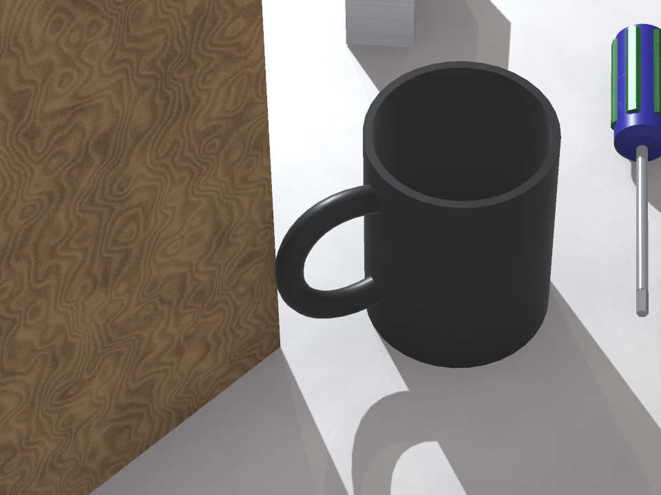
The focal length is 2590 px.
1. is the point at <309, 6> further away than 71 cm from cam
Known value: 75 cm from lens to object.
Yes.
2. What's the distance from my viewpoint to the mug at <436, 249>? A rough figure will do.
That's 63 cm.
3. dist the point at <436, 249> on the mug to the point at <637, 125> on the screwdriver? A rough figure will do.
I get 9 cm.
